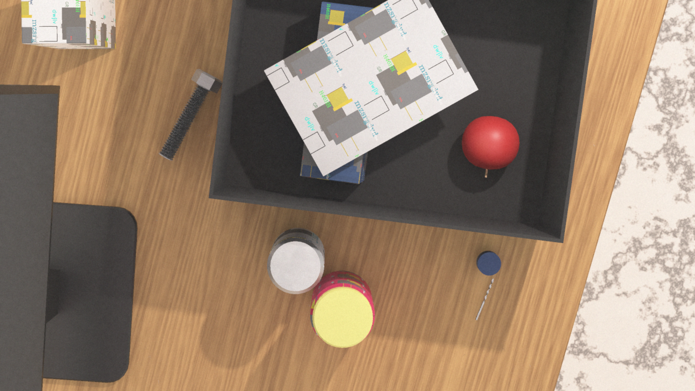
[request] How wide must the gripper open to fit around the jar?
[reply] 0.07 m.
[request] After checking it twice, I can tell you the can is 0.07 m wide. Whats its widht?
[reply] 0.07 m.
